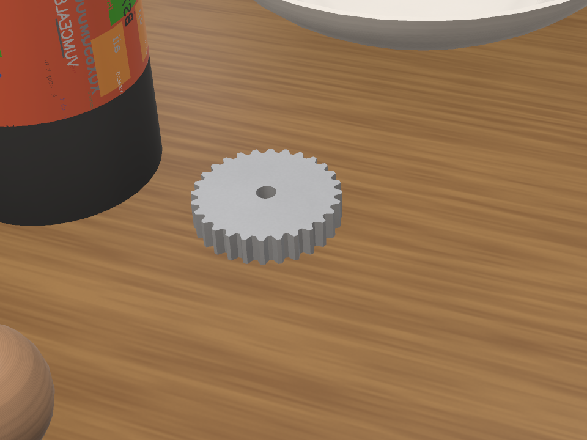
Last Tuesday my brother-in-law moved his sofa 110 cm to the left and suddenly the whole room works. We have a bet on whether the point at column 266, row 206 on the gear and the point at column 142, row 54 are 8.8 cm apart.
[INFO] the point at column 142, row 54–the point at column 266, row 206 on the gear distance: 6.5 cm
